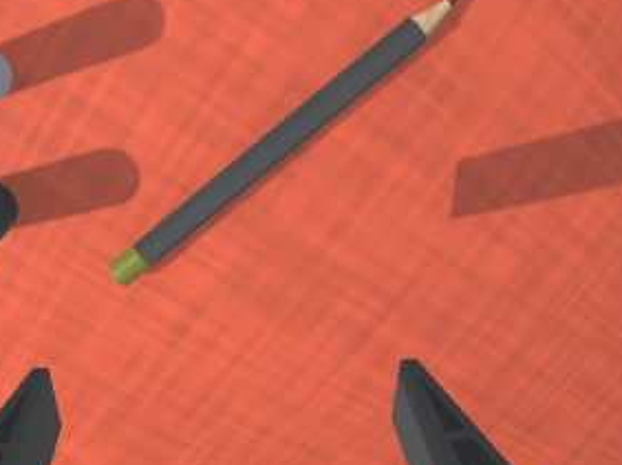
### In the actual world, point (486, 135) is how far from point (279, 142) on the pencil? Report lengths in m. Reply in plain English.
0.065 m

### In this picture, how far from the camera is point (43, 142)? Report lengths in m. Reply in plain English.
Somewhere near 0.161 m.

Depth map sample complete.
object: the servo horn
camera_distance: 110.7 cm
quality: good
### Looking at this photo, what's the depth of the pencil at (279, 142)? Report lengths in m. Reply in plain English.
That's 0.162 m.

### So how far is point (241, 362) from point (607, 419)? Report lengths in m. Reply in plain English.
Around 0.165 m.

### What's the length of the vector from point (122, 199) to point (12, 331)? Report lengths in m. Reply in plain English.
Roughly 0.066 m in a straight line.

